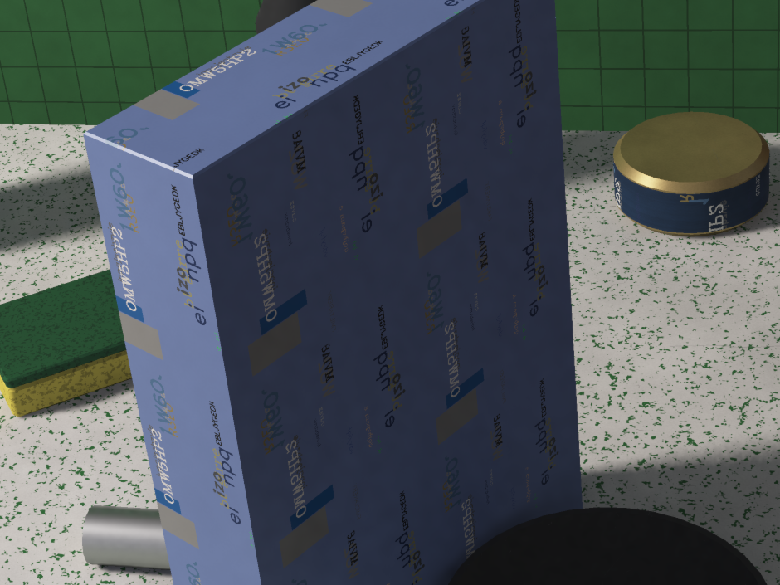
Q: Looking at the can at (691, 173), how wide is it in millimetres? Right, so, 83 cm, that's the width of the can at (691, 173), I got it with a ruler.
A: 83 cm can't be right. It looks like about 83mm.
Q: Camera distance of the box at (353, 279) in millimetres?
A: Roughly 717mm.
